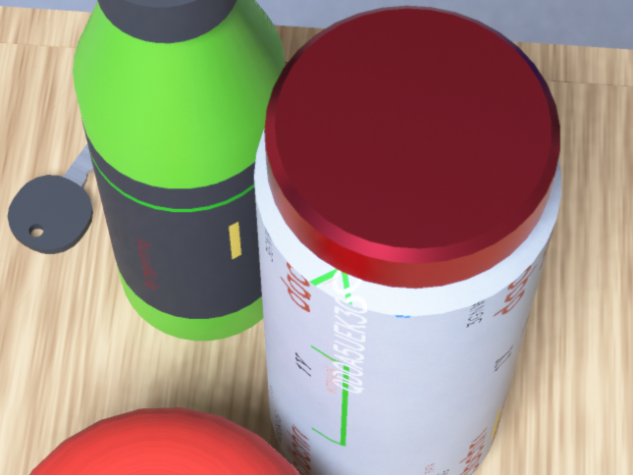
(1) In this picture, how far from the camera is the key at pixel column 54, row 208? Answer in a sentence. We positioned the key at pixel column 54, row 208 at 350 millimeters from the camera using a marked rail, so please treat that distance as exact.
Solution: It's 350 millimeters away.
